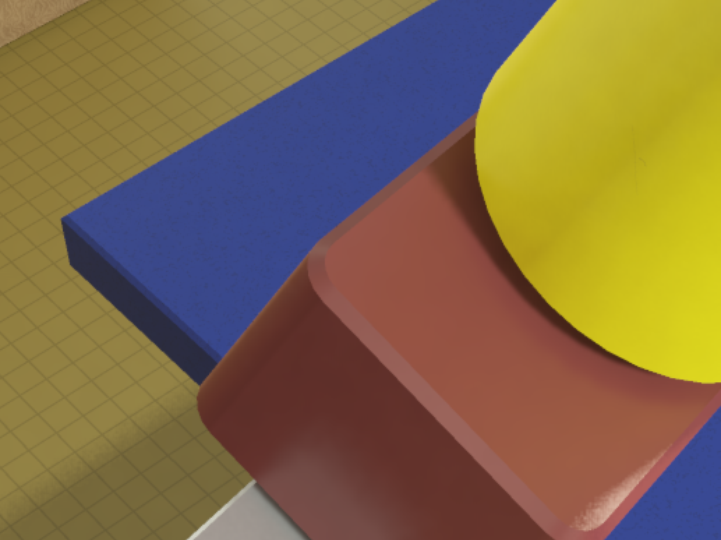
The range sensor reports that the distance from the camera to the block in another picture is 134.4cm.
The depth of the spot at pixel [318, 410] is 23.6cm.
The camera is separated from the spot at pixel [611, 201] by 22.1cm.
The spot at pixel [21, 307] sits 176.2cm from the camera.
